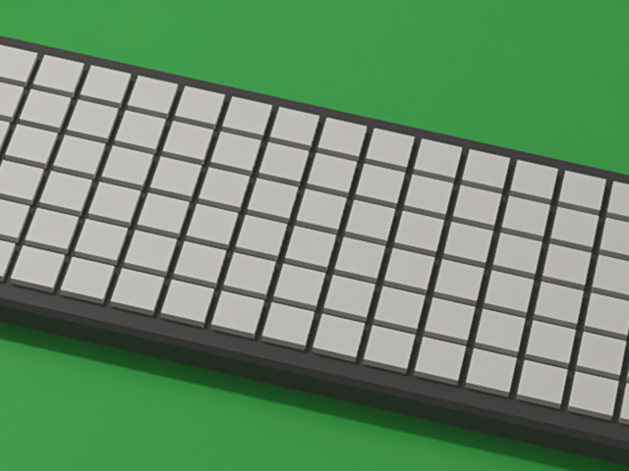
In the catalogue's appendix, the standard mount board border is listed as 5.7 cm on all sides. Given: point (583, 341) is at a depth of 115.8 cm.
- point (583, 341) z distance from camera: 115.8 cm
